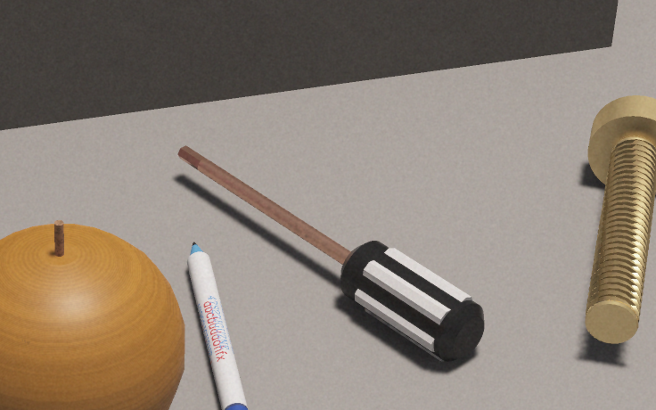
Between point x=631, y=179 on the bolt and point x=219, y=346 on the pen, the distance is 14.6 centimeters.
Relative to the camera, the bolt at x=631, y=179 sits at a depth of 70.4 centimeters.
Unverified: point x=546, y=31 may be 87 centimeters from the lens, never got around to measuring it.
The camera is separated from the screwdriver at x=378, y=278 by 66.3 centimeters.
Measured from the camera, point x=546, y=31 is 79.8 centimeters away.
